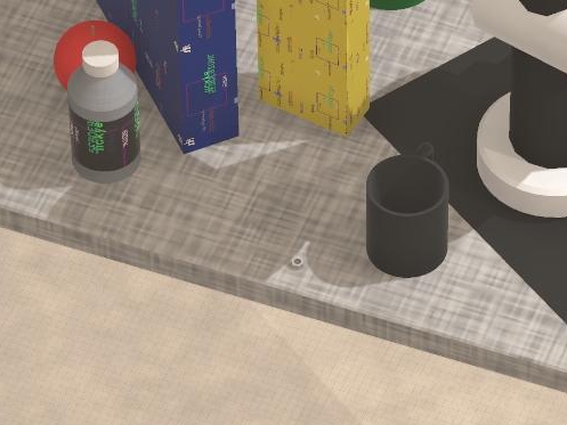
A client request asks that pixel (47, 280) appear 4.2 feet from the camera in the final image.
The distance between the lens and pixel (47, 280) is 17.2 feet.
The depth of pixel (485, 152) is 13.5 feet.
